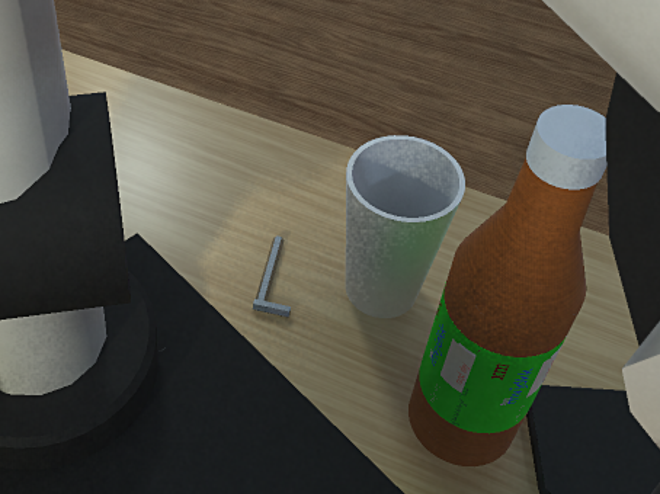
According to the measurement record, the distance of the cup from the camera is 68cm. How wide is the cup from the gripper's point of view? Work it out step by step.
Depth = 68.0 cm (given)
Edge pixels: (346, 226), (447, 227)
Size in pixels = √((447 − 346)² + (227 − 226)²) = 101 px
Focal length ≈ 910 px
Physical size = depth × size in pixels / focal length = 68.0 × 101 / 910 = 7.5 cm
